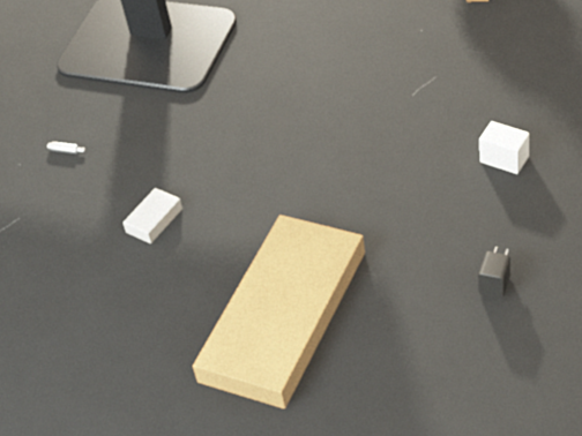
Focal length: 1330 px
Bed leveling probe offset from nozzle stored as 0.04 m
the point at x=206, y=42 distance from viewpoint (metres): 1.83
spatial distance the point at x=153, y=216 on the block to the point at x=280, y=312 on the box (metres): 0.23
